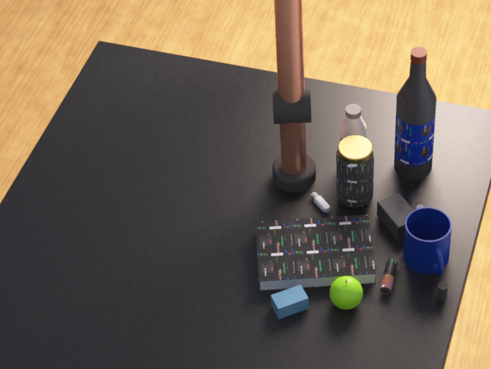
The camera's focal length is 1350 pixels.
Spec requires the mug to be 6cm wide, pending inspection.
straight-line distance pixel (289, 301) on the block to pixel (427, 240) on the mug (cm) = 31
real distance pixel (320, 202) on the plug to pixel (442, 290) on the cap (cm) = 32
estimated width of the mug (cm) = 8
